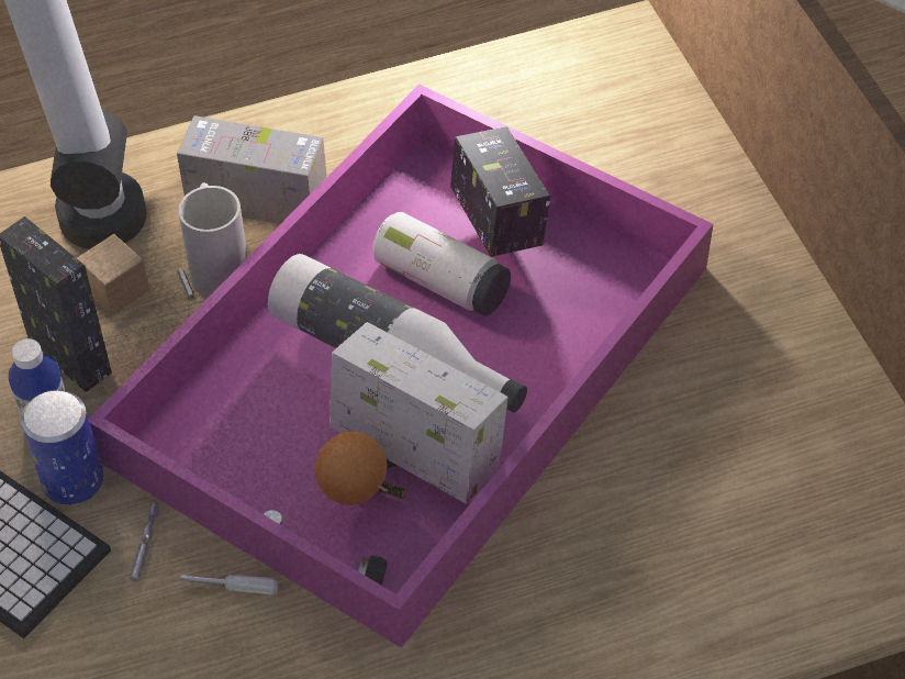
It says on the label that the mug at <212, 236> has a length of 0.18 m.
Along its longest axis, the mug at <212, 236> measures 0.18 m.
